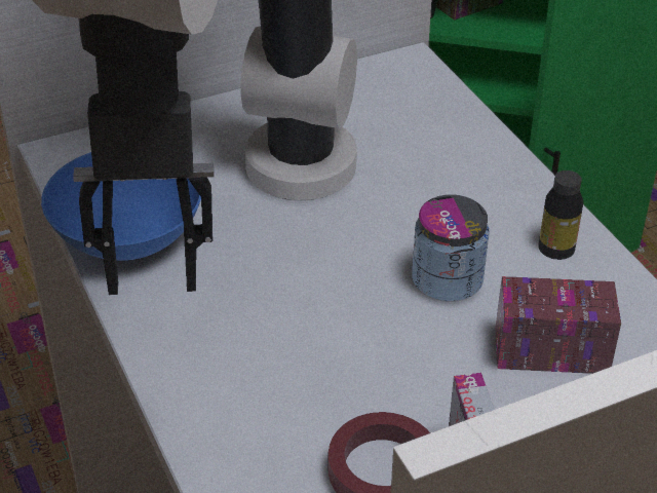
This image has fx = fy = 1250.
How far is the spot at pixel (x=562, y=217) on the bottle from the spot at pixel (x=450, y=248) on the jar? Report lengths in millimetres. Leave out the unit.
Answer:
152
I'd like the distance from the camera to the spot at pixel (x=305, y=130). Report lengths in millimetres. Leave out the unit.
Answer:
1492
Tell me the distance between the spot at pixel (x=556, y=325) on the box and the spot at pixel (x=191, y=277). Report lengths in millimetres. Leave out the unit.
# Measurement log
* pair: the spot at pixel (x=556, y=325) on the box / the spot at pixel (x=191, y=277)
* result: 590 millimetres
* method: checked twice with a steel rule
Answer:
590
